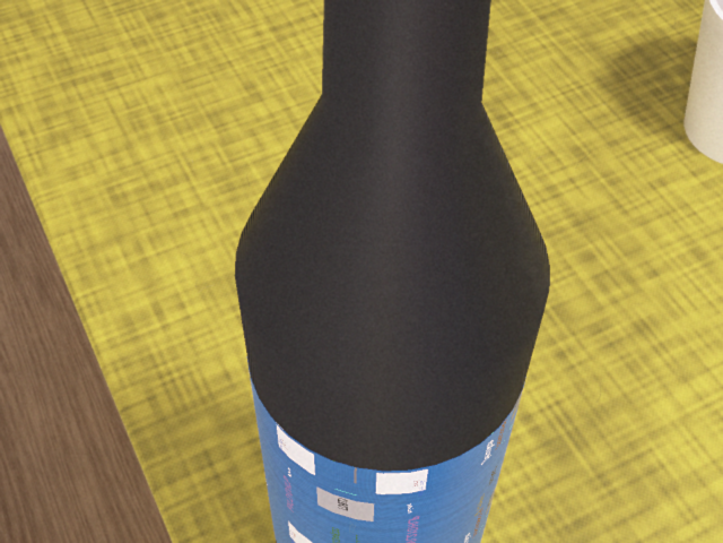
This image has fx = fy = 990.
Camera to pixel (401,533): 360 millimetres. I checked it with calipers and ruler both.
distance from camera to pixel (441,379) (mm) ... 280
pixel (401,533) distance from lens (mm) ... 360
